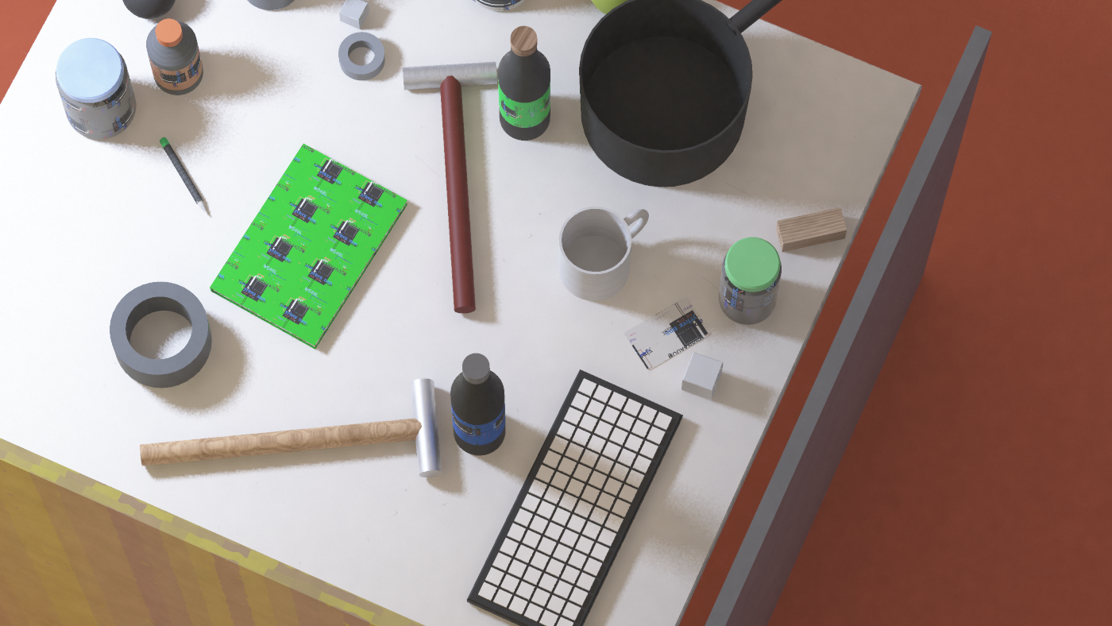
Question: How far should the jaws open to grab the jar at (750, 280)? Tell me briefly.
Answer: The width of the jar at (750, 280) is 0.07 m.

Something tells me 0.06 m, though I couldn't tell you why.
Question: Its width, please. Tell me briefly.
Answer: The physical width of the jar at (750, 280) comes out to 0.07 m.

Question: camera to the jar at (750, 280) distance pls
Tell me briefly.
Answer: The z-distance from the camera to the jar at (750, 280) is 4.14 m.

